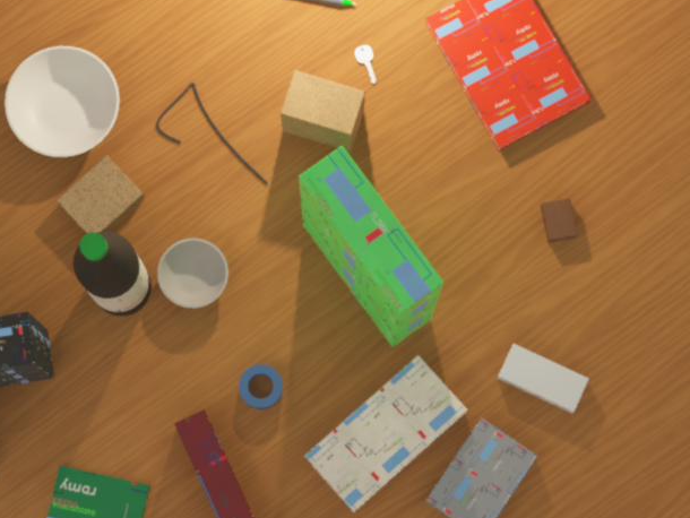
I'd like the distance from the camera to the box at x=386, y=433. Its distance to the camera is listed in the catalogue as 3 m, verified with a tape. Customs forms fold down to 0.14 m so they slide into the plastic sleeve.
3 m
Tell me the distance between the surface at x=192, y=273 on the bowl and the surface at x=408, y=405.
Around 0.41 m
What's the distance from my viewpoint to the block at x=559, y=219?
Around 3.08 m
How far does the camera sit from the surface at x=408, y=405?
Around 3.01 m
